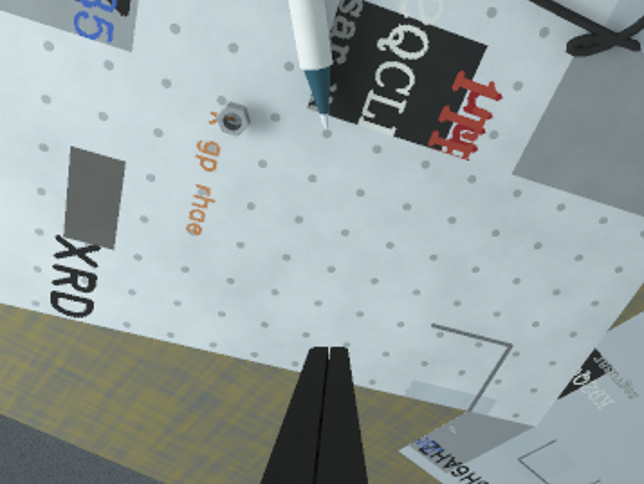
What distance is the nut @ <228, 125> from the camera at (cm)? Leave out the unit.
25.6

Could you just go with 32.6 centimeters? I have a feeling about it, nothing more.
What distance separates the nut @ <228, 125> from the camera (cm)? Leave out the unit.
25.6

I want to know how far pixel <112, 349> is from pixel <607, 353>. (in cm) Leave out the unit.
30

